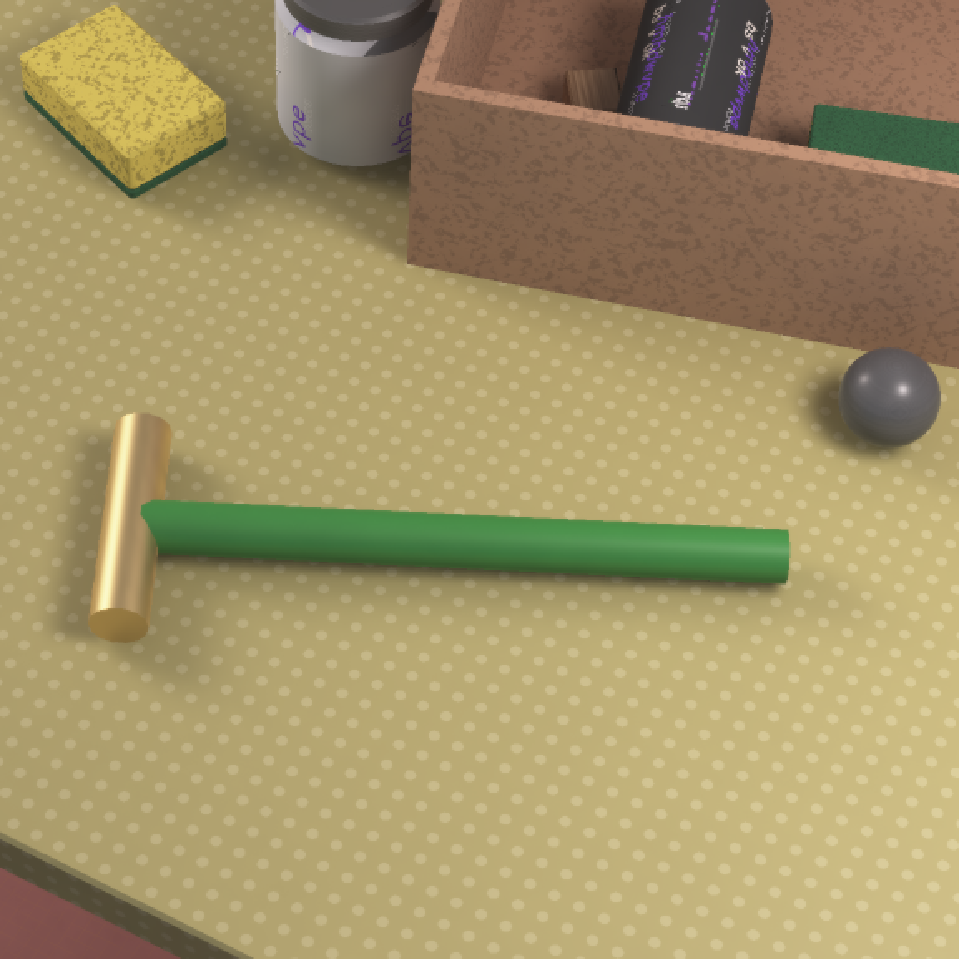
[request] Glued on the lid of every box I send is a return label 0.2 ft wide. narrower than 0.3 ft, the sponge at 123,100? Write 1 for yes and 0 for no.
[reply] 1
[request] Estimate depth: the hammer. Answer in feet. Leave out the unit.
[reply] 4.2
